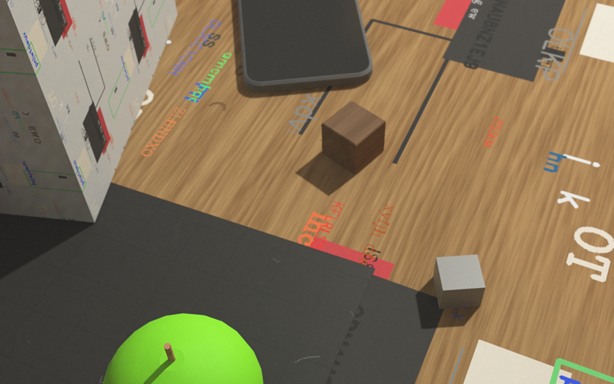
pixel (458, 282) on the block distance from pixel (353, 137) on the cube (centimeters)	9.5
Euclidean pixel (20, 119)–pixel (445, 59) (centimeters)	25.1
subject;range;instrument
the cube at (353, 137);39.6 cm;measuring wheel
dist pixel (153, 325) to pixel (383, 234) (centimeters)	13.6
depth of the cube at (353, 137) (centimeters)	39.6
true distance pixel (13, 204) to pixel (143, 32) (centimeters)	12.2
